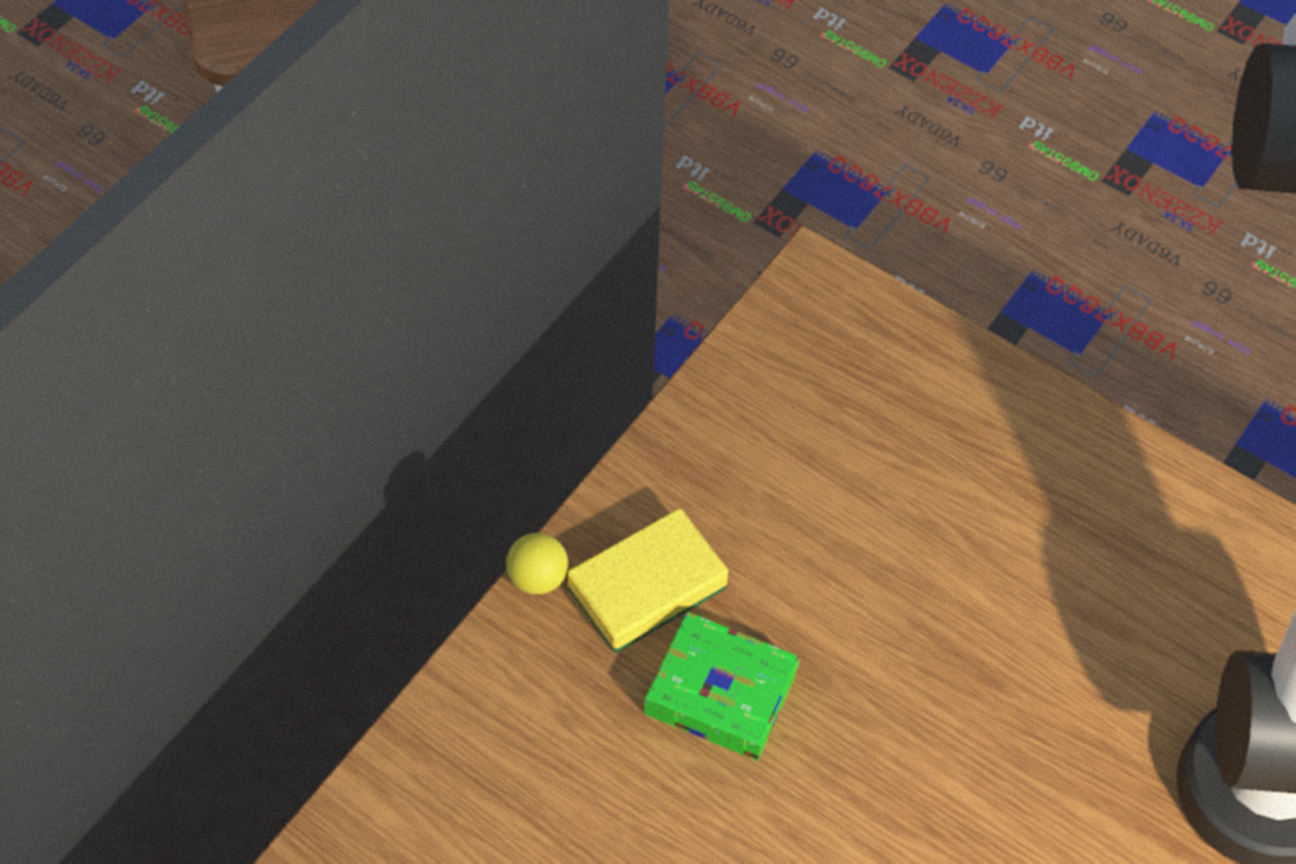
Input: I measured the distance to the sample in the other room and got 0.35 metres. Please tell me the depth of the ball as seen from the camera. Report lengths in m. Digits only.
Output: 1.4
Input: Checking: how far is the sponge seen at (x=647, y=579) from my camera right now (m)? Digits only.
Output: 1.41
